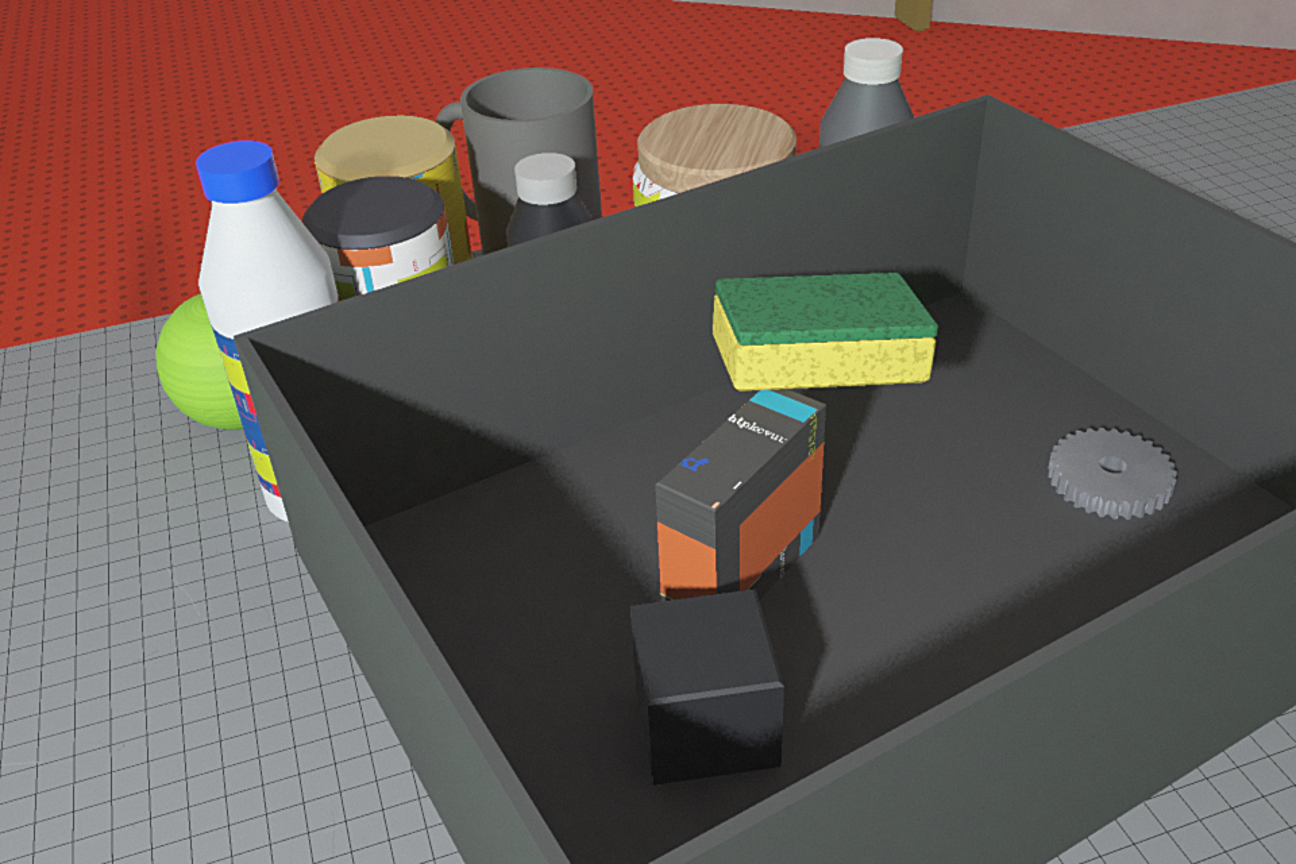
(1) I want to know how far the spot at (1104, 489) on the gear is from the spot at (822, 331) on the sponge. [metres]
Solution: approx. 0.162 meters
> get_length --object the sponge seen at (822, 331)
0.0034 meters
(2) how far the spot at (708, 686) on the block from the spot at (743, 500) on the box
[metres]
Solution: approx. 0.081 meters
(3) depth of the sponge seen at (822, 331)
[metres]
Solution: approx. 0.518 meters
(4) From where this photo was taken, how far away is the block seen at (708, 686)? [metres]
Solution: approx. 0.444 meters
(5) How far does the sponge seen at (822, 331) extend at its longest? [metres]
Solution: 0.0034 meters can't be right. It looks like about 0.094 meters.
